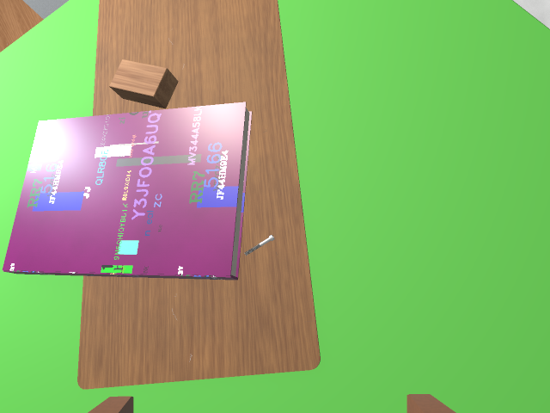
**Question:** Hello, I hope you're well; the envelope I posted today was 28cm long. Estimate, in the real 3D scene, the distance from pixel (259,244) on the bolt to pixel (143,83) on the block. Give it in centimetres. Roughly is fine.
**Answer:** 19

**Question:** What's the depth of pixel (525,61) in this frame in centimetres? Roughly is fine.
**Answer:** 33

